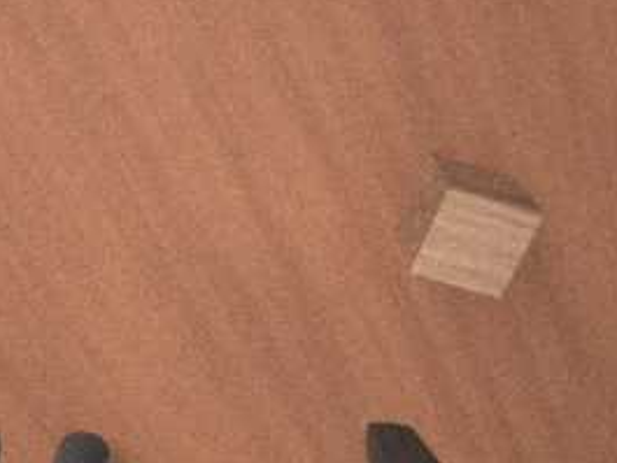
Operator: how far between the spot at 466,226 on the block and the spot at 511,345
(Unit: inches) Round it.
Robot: 3
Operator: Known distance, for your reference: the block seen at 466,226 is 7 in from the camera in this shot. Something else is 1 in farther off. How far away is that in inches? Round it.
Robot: 8
